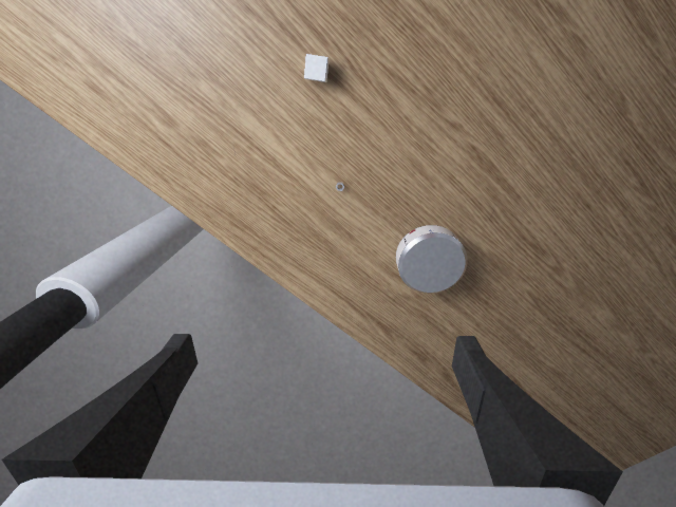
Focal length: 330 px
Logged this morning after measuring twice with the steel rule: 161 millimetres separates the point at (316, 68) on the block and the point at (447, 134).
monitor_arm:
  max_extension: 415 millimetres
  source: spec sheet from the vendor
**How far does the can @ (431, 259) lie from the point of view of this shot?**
402 millimetres

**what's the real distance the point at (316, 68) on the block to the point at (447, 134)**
161 millimetres

